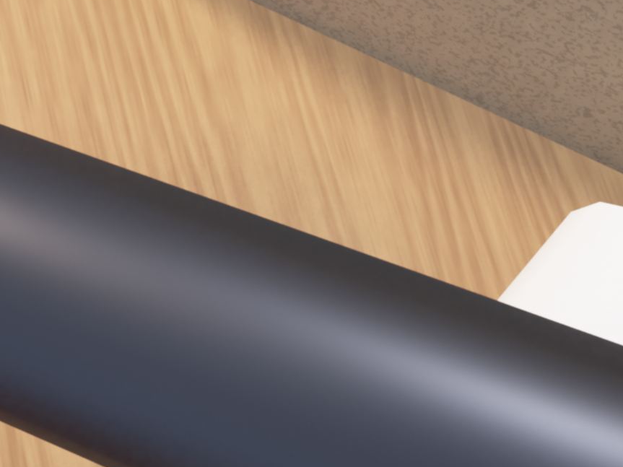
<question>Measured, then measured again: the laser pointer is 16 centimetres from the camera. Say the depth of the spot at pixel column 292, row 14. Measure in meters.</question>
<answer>0.552 metres</answer>
